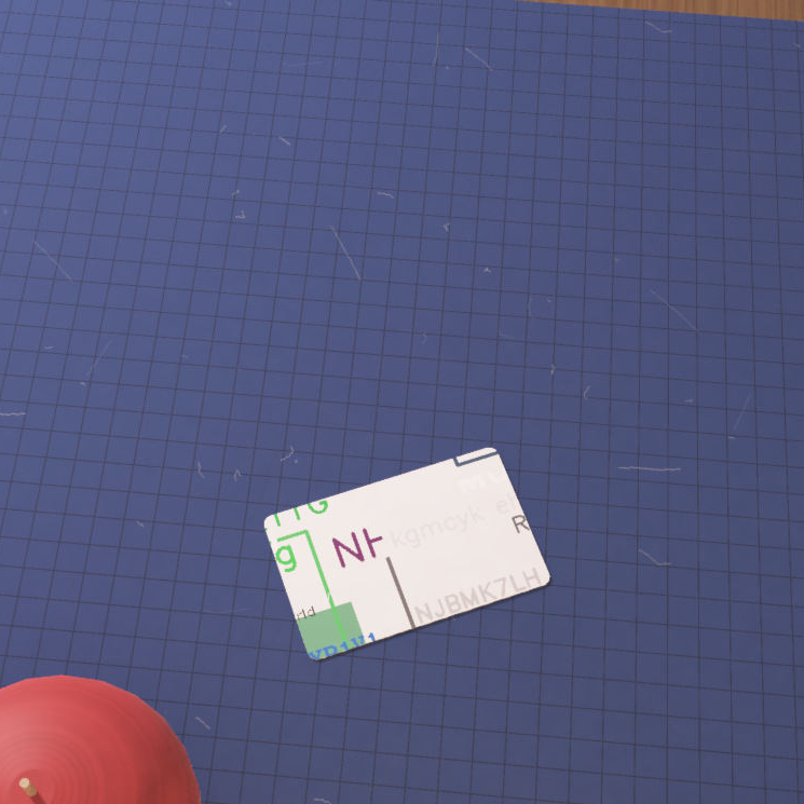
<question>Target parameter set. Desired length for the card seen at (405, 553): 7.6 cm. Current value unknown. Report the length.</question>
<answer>approximately 8.5 cm</answer>
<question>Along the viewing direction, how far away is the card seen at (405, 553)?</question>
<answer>approximately 51.1 cm</answer>
